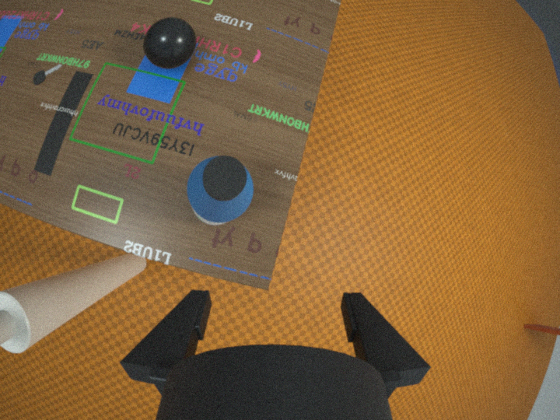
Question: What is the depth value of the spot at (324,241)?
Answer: 132 centimetres

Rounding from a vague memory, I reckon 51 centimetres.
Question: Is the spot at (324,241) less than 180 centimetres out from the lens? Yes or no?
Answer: Yes

